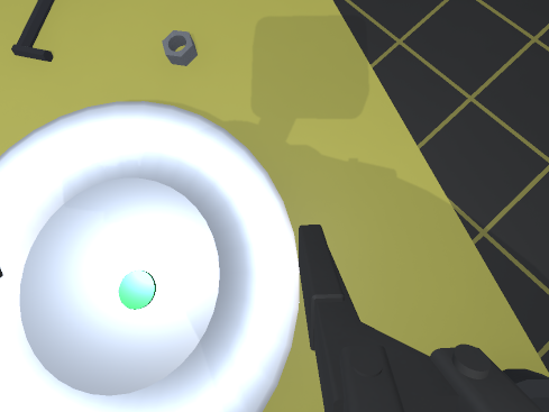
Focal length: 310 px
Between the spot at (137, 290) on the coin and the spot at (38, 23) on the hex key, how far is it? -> 8.4 inches
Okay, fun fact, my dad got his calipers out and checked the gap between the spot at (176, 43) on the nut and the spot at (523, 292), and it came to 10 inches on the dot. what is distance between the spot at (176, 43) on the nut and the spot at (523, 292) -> 10 inches
